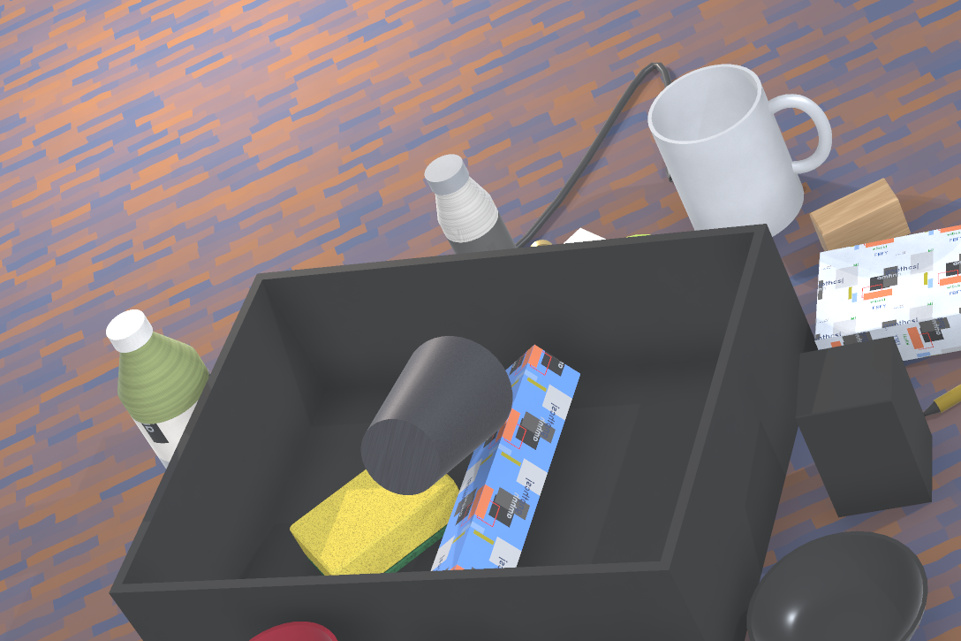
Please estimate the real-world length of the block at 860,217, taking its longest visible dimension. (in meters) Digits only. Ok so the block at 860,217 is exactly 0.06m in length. 0.06
